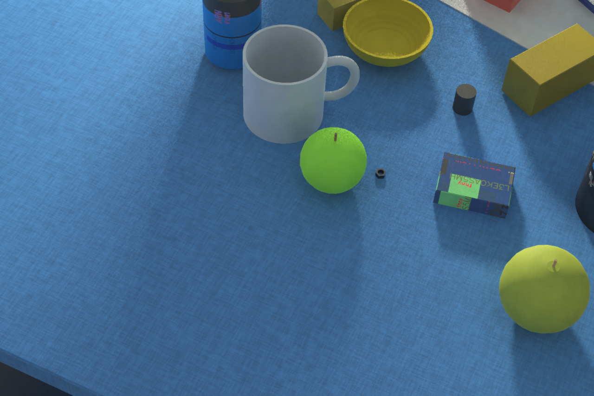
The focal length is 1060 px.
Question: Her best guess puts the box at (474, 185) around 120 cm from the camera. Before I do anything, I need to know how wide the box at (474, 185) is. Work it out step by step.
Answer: Distance from the camera ≈ 105.7 cm
Edges: (439, 177), (511, 193)
Size in pixels = sqrt((511 - 439)^2 + (193 - 177)^2) = 74 px
True size = distance from the camera * size in pixels / focal length = 105.7 * 74 / 1060 = 7.4 cm
